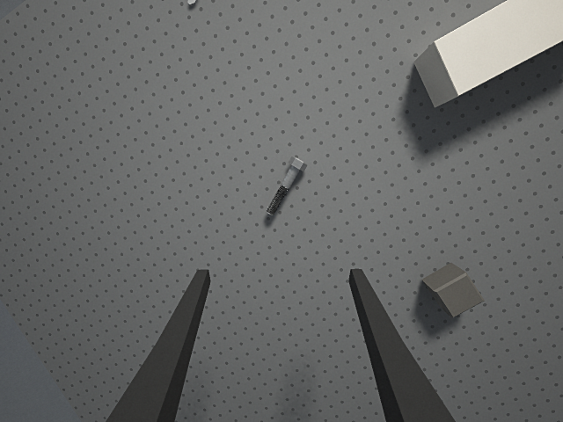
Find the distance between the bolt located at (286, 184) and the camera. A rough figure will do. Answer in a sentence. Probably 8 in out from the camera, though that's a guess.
The bolt located at (286, 184) sits about 9 in away.
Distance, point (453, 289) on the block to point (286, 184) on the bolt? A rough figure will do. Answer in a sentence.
My estimate is 6 in.
